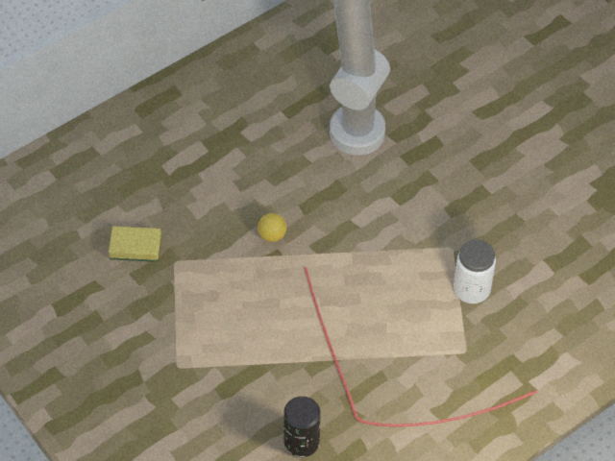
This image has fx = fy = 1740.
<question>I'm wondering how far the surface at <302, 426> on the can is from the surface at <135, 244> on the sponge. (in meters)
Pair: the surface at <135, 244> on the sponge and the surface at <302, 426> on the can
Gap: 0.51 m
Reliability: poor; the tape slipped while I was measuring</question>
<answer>0.57</answer>
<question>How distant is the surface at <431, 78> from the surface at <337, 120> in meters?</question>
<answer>0.25</answer>
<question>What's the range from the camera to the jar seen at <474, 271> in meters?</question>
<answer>3.29</answer>
